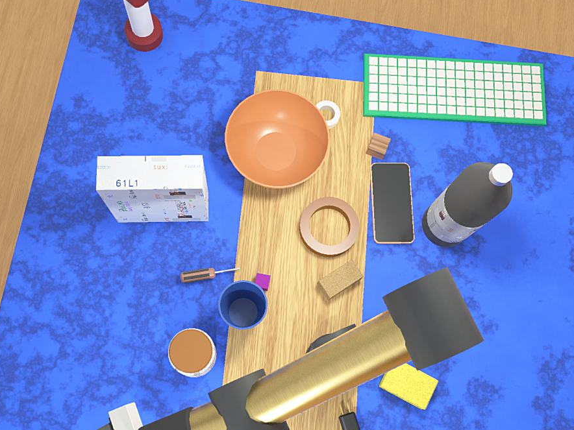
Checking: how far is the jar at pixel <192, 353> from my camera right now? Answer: 116.9 cm
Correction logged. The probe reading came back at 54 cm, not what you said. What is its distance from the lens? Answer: 54 cm
